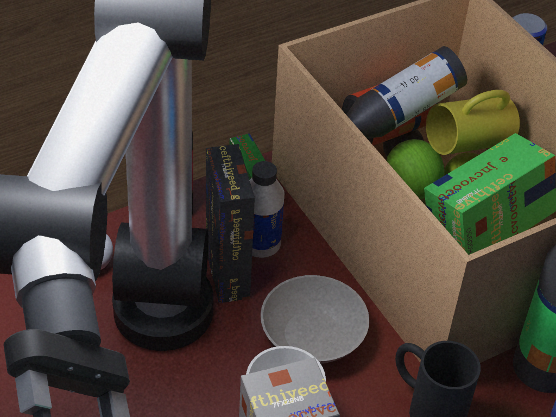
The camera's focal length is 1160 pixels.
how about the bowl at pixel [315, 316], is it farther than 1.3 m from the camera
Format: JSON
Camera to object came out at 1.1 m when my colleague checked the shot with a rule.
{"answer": false}
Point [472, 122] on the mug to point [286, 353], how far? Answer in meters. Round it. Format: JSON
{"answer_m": 0.3}
